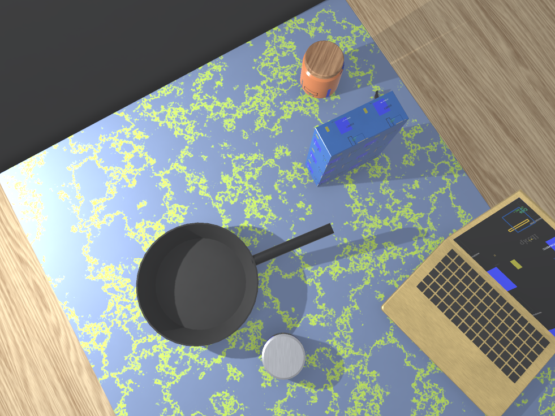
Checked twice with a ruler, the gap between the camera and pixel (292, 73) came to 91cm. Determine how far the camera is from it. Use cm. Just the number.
91
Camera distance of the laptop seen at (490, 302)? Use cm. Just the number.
81.7
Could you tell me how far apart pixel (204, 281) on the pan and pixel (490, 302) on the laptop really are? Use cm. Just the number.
54.5
